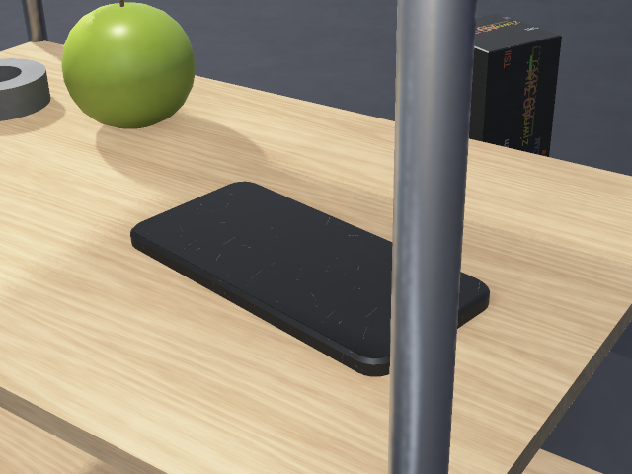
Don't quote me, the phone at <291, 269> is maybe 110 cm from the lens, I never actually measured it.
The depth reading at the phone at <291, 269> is 39 cm.
